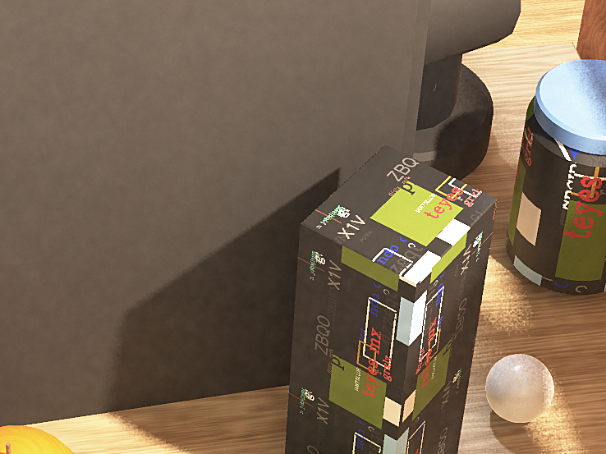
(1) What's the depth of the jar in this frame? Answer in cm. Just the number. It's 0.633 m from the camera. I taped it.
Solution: 63.3
